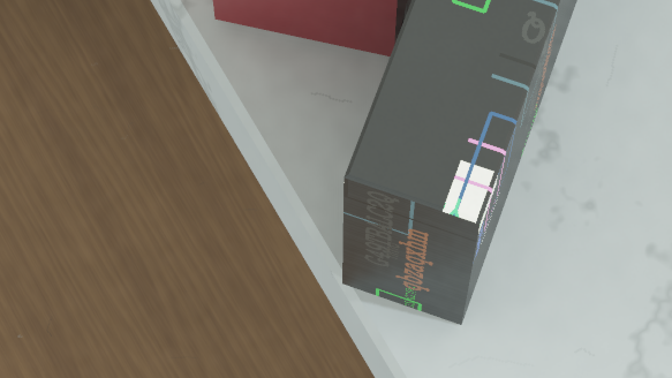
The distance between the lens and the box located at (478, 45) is 48.1 centimetres.
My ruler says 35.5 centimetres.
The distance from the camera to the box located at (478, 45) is 35.5 centimetres.
